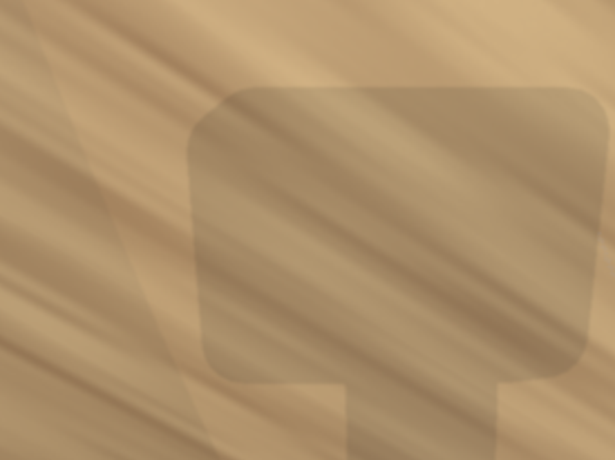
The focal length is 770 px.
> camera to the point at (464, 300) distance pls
9.2 centimetres
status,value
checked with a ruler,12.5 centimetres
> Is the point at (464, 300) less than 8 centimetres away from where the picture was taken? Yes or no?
no
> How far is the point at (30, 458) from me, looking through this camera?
13 centimetres
